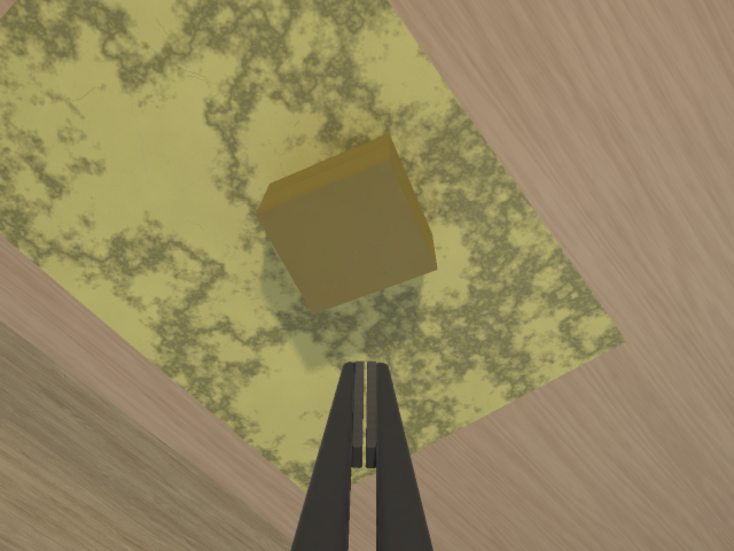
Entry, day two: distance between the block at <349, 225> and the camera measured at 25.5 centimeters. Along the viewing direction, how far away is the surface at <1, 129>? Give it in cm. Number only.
27.5
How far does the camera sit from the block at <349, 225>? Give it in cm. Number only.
25.5
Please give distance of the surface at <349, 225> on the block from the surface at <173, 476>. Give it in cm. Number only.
128.1
